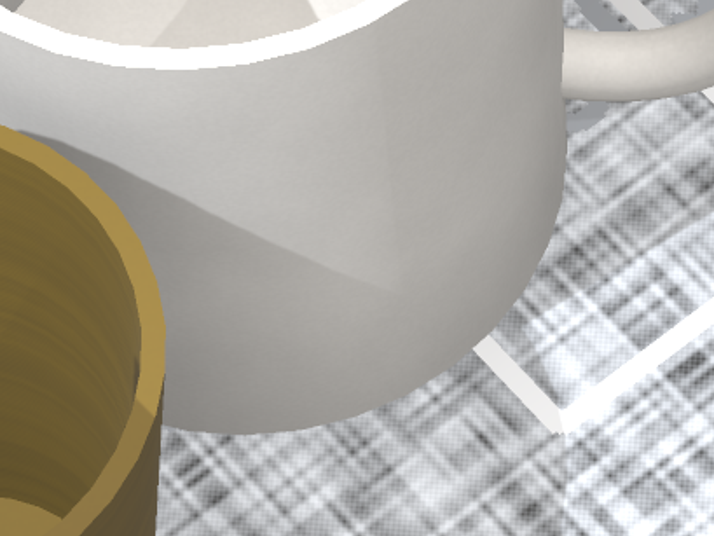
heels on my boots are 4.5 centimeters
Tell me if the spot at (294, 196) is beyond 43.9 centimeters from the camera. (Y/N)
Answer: Y
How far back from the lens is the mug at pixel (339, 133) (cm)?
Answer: The mug at pixel (339, 133) sits about 58.5 centimeters away.
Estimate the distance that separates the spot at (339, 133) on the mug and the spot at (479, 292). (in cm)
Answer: Straight line: 6.7 centimeters.
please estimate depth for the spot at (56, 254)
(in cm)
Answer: That's 58.6 centimeters.
